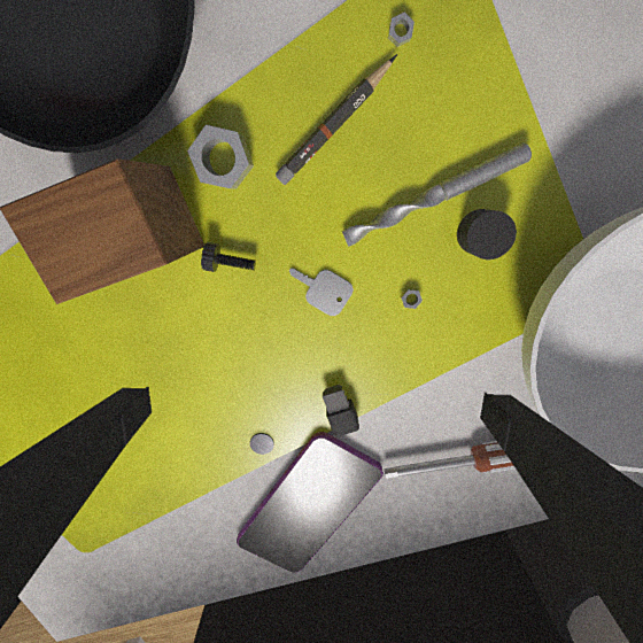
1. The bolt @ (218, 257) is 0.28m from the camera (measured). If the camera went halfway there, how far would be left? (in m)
0.14
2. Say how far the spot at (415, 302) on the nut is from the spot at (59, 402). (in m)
0.318
